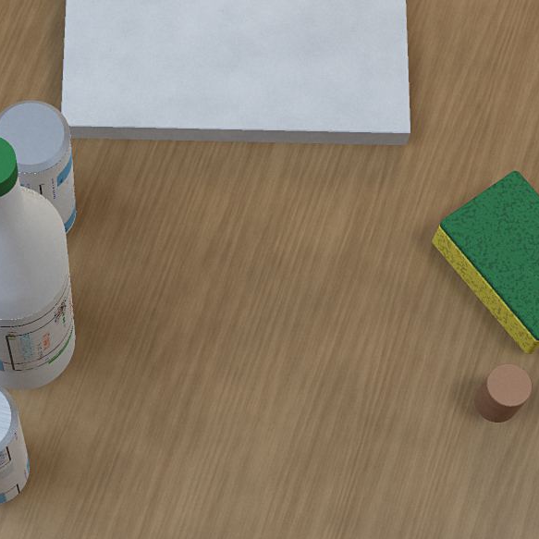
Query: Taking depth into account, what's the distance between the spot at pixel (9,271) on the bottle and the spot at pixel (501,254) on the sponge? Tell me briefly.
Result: Roughly 38.2 cm.
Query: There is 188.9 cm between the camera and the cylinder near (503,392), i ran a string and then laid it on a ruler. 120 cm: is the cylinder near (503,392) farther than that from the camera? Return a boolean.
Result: True
